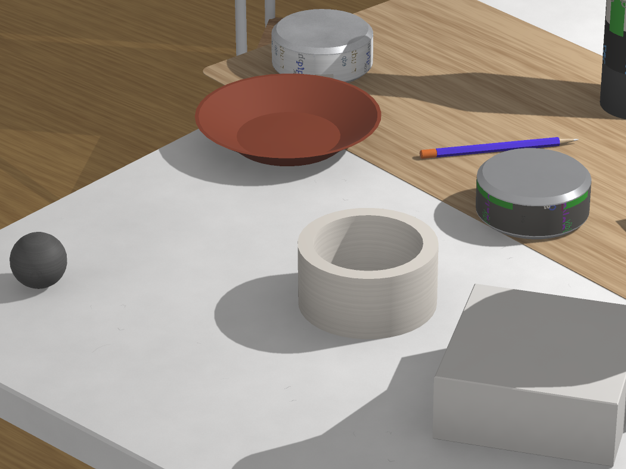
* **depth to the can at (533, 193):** 163 cm
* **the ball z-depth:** 155 cm
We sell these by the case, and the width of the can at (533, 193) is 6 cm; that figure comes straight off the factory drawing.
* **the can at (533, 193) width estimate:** 6 cm
